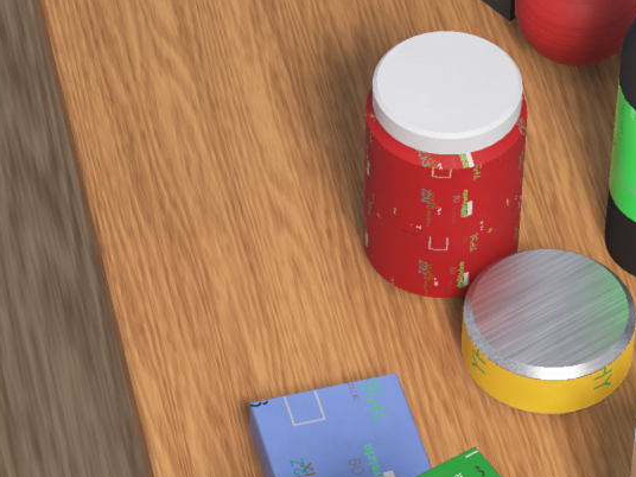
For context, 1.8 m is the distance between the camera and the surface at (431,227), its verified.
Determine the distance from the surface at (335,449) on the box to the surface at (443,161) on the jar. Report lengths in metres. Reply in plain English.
Straight line: 0.15 m.
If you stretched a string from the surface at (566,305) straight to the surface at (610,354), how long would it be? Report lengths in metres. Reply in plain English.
0.04 m
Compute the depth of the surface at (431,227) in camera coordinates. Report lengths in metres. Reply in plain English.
It's 1.8 m, as stated.
